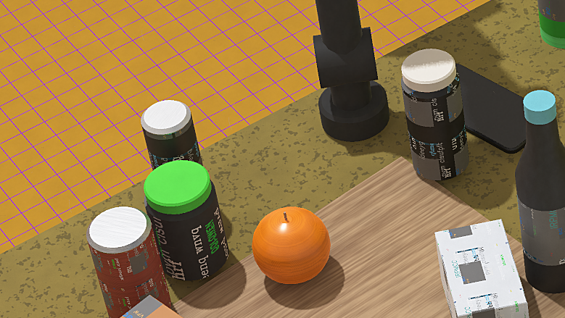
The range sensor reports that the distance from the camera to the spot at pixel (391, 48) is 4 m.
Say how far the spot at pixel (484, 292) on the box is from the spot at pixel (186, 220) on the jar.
Roughly 0.32 m.
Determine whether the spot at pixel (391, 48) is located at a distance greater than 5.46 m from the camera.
No.
